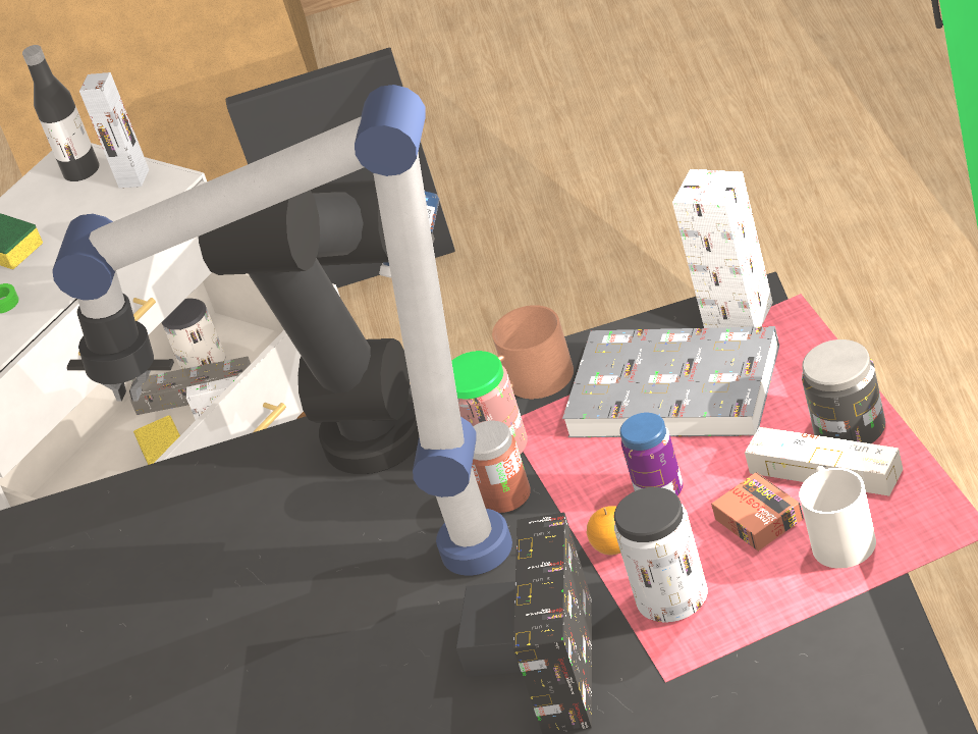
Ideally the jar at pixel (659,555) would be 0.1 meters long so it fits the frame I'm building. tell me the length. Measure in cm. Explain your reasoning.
Distance from the camera ≈ 333.7 cm
Endpoints: (642, 489), (677, 620)
Size in pixels = √((677 - 642)² + (620 - 489)²) = 136 px
Focal length ≈ 2850 px
Real size = distance from the camera · size in pixels / focal length = 333.7 · 136 / 2850 = 15.9 cm
